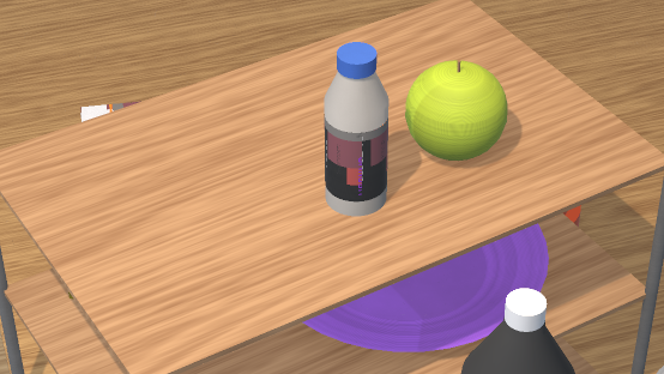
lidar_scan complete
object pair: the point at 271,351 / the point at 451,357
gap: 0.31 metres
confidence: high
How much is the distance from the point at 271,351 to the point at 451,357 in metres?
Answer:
0.31 metres
